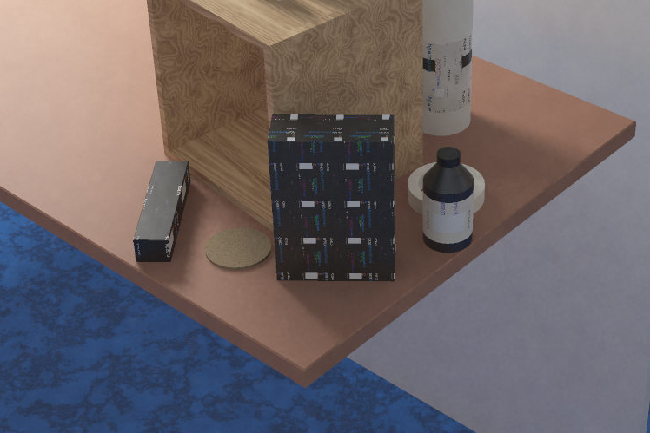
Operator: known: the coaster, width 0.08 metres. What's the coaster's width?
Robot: 0.08 metres
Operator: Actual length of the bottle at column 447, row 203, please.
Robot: about 0.13 metres
